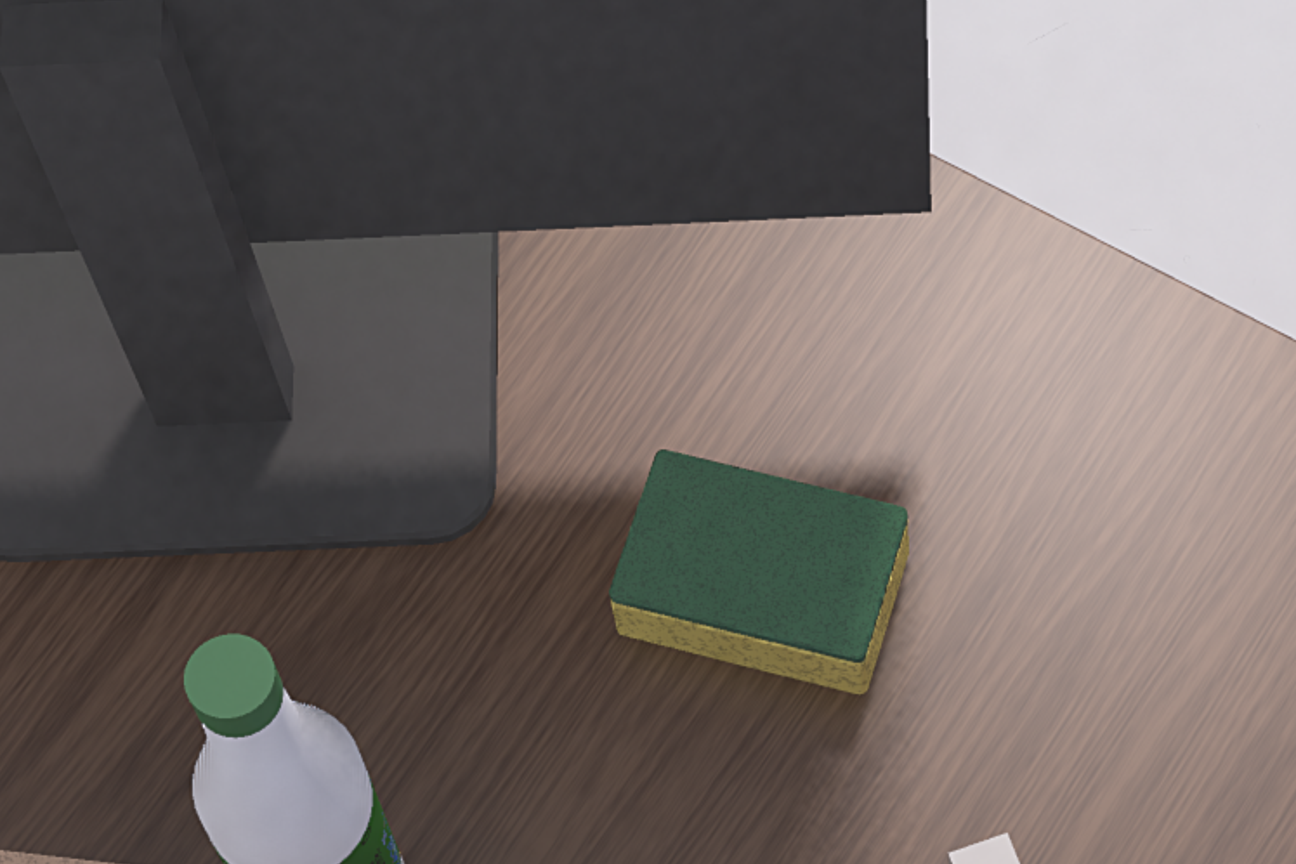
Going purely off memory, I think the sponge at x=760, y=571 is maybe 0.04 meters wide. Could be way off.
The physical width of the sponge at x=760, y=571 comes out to 0.07 meters.
